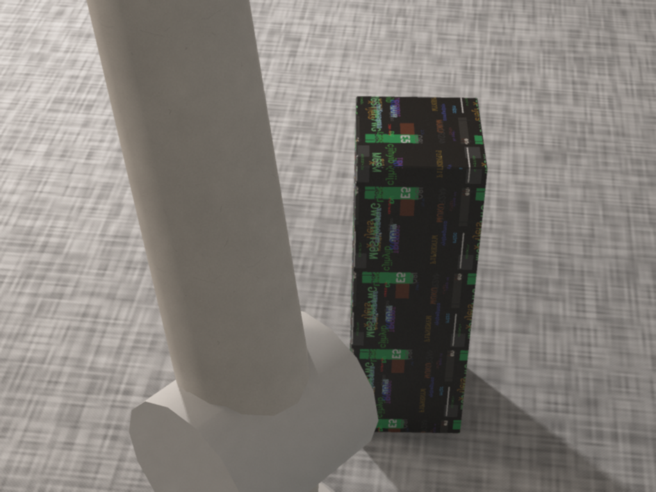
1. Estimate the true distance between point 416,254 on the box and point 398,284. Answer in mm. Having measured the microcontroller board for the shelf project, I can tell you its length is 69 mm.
24 mm
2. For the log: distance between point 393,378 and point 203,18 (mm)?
347 mm
